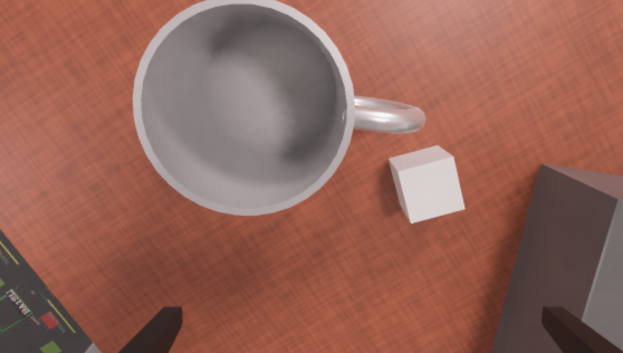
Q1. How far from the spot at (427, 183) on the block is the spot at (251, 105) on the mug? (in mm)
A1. 108 mm

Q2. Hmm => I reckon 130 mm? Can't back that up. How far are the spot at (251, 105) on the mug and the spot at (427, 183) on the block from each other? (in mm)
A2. 108 mm

